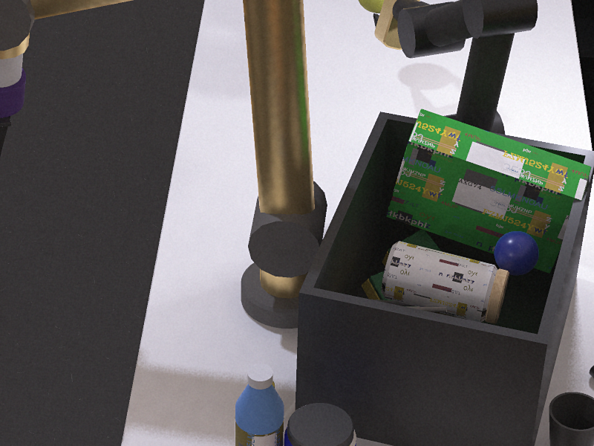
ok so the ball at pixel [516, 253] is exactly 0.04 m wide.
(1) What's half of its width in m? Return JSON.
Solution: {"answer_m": 0.02}
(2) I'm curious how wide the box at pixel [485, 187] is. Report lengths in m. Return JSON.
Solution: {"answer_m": 0.17}
